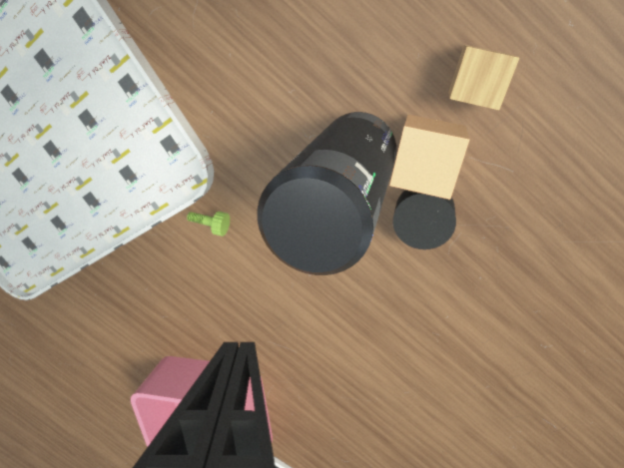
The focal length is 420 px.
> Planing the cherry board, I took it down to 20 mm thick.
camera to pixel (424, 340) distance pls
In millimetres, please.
about 356 mm
